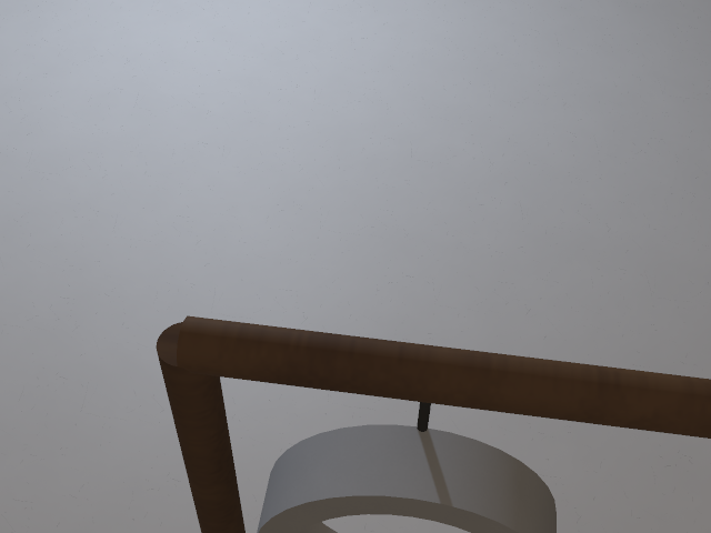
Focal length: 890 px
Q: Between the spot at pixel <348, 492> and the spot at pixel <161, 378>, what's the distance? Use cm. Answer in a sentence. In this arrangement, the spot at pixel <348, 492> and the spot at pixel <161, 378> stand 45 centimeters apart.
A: It comes to 45 cm.
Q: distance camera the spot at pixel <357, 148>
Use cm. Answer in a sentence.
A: It's 80 cm away.
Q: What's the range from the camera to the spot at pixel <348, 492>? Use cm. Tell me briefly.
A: 19.9 cm from the camera.
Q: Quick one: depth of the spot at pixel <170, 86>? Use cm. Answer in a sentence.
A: The camera is 85.9 cm from the spot at pixel <170, 86>.
